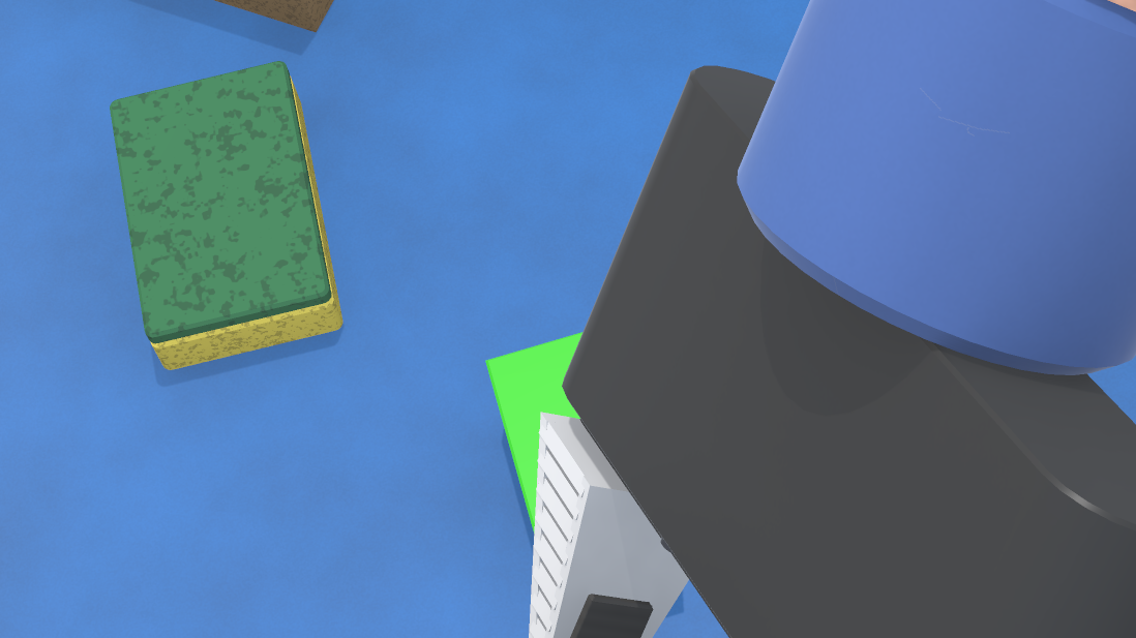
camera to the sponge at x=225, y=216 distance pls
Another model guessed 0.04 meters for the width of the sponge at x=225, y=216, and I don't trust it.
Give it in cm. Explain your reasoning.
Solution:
True size ≈ 6.0 cm
Edges: (129, 233), (319, 197)
Apparent size = √((319 − 129)² + (233 − 197)²) = 193 px
Focal length ≈ 3100 px
Depth = focal length × true size ÷ apparent size = 3100 × 6.0 ÷ 193 = 96.4 cm
